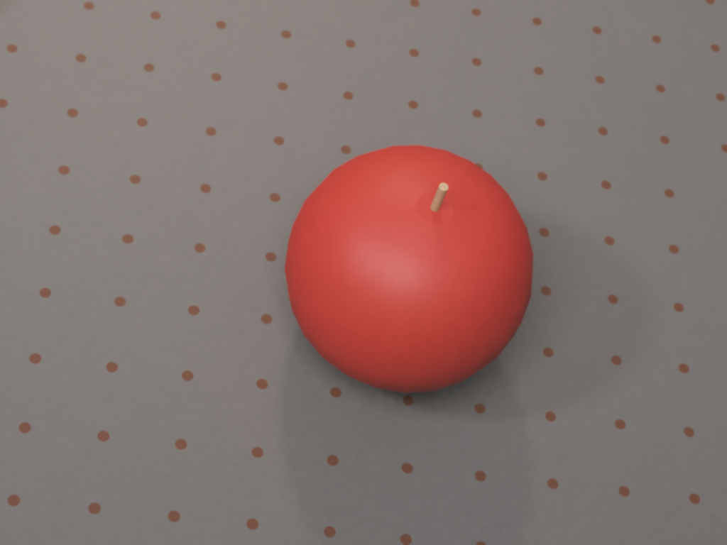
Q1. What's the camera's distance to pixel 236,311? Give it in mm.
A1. About 473mm from the camera.

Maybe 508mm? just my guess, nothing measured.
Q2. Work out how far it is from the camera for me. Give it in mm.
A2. The camera is 473mm from pixel 236,311.

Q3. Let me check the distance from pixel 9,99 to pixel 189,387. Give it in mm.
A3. About 111mm.

